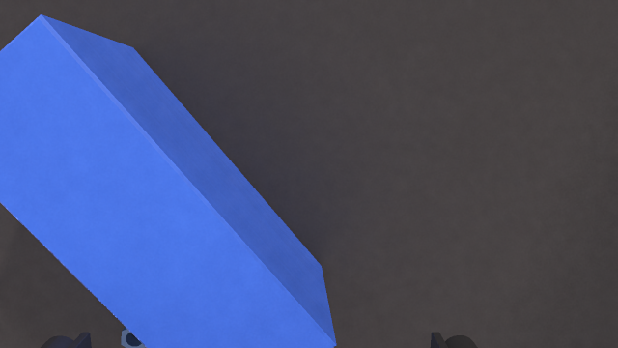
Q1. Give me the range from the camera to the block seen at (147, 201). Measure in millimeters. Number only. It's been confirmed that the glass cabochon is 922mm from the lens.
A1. 93

